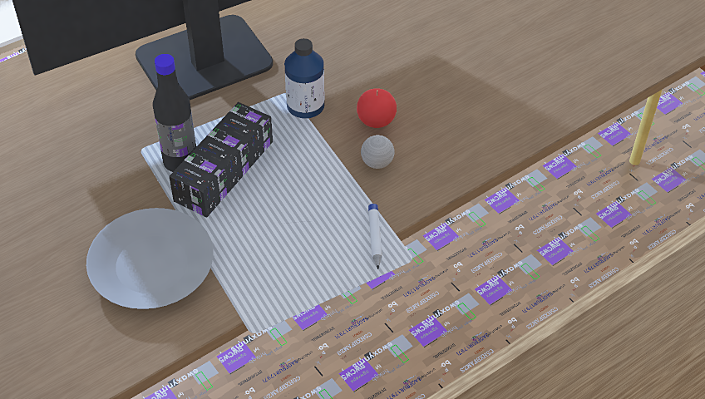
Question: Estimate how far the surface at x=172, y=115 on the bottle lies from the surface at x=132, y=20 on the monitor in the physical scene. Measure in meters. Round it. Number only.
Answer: 0.2

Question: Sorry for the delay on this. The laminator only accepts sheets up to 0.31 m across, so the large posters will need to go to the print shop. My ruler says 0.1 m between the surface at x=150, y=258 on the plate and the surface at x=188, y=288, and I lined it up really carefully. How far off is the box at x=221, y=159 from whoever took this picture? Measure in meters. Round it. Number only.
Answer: 1.8

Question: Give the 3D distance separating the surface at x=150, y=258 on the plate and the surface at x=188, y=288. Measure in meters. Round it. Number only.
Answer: 0.1

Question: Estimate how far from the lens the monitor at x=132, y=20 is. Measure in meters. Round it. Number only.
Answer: 1.9

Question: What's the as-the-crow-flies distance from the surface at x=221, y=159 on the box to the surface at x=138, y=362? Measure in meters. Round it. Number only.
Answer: 0.4

